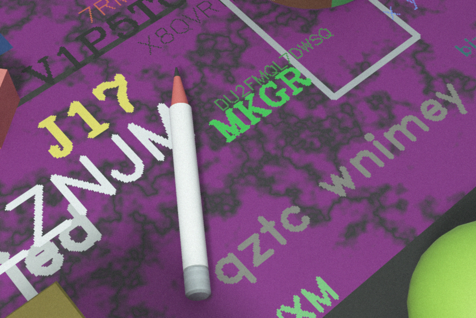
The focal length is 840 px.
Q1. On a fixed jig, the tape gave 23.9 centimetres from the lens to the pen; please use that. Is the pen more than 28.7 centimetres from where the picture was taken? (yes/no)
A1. No.

